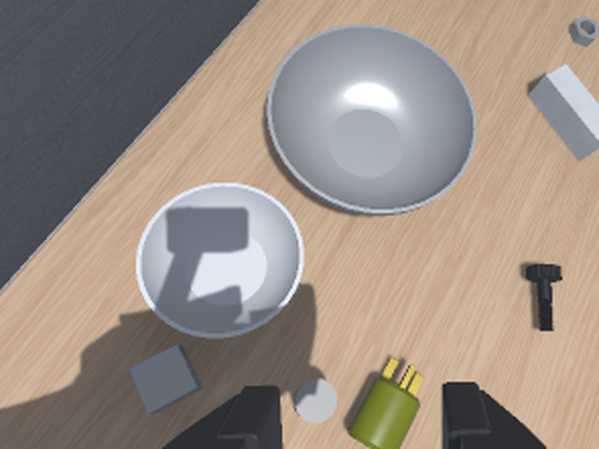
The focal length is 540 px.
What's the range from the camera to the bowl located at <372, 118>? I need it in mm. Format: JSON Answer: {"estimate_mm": 460}
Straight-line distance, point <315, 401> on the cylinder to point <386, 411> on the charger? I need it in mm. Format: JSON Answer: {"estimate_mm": 50}
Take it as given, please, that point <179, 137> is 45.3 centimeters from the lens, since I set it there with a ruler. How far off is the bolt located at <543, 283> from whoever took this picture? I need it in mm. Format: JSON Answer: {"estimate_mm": 405}
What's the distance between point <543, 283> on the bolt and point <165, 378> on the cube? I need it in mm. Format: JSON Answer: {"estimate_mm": 283}
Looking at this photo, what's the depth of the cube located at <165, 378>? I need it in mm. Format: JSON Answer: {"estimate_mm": 369}
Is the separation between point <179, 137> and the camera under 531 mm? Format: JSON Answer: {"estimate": true}
